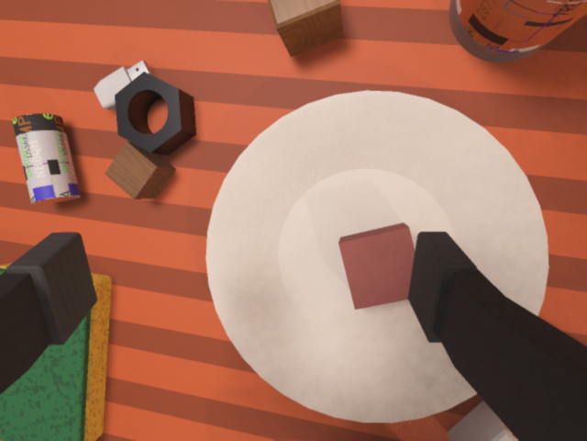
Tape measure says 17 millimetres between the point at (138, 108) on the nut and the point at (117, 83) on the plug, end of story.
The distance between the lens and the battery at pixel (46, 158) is 185 millimetres.
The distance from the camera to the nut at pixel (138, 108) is 186 millimetres.
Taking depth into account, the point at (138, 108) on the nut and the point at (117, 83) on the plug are 17 millimetres apart.
